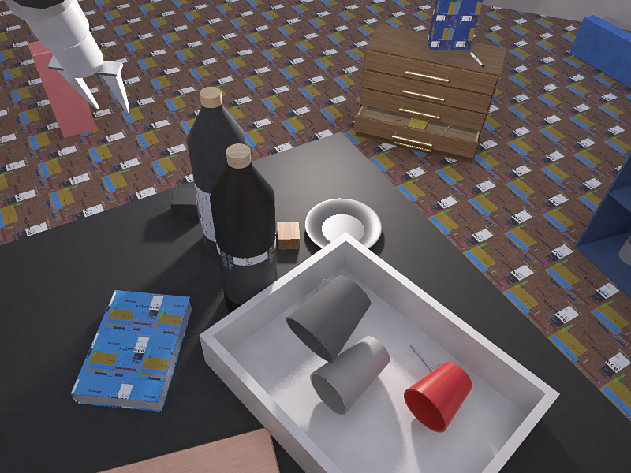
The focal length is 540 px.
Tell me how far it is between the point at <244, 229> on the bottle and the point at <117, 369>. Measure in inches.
11.1 inches
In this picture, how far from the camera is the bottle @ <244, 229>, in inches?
28.1 inches
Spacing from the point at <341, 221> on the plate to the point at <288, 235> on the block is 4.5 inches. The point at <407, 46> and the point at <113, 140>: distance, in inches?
49.9 inches
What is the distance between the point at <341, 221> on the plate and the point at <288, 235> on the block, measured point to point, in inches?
4.5 inches
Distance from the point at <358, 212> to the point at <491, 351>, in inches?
14.4 inches
